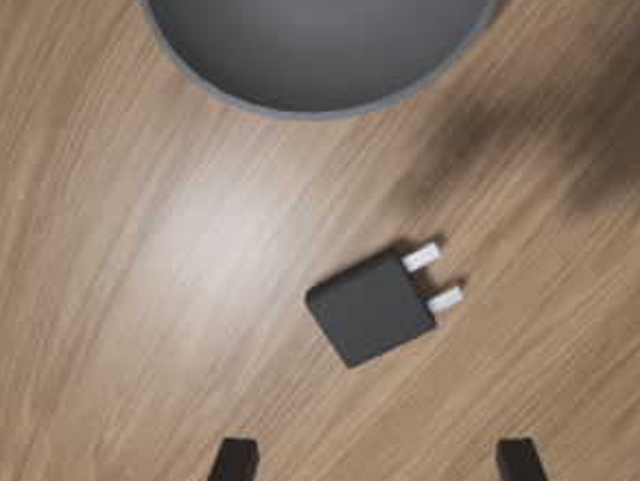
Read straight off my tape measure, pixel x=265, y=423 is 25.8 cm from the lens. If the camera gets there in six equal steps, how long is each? 4.3 cm.
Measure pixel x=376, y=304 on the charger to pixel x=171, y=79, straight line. 13.1 cm.
